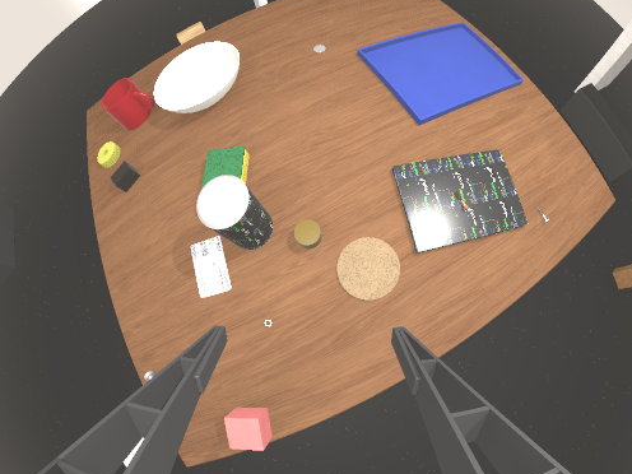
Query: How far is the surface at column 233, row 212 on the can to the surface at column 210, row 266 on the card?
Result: 0.153 meters
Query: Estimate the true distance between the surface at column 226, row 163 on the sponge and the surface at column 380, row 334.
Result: 0.34 meters
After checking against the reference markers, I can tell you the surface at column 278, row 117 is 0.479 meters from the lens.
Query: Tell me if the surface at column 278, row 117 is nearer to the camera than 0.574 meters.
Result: Yes
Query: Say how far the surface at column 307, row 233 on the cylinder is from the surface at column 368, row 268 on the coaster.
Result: 0.096 meters
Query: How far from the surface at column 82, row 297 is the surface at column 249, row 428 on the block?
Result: 1.511 meters
